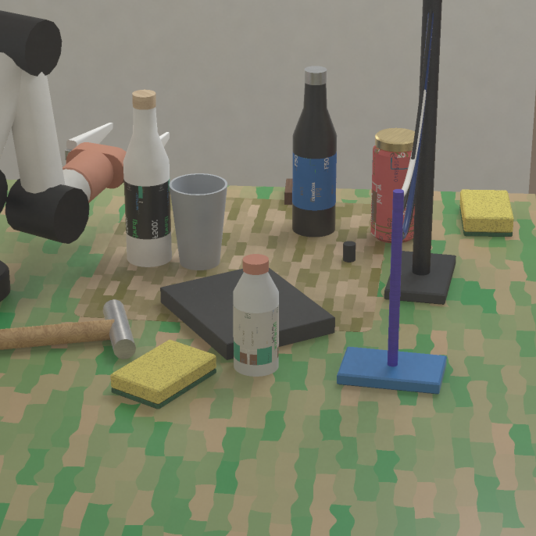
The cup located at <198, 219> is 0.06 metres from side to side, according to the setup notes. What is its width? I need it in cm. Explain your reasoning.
Real span: about 6.0 cm (from the question)
There's nothing to calculate: the width is 6.0 cm.
